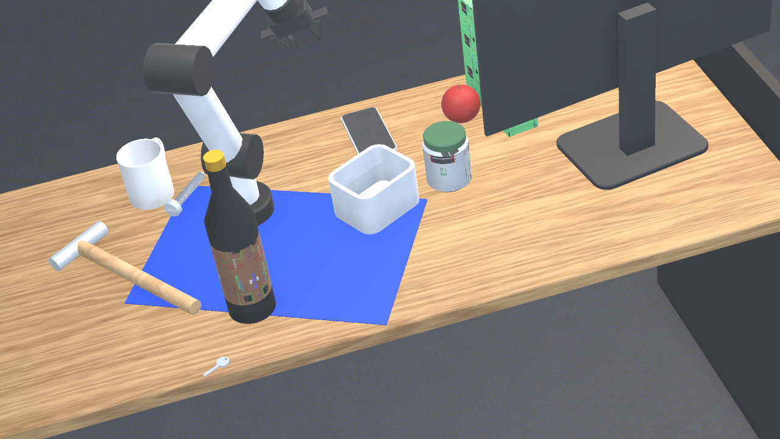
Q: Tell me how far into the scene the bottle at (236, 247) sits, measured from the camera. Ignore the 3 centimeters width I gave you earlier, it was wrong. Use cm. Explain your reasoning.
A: True span: about 7.5 cm
Opposite edges: (209, 242), (258, 230)
Span in pixels = sqrt((258 - 209)^2 + (242 - 230)^2) = 50 px
Focal length: about 1340 px
Distance = focal length * true span / span in pixels = 1340 * 7.5 / 50 = 201.0 cm
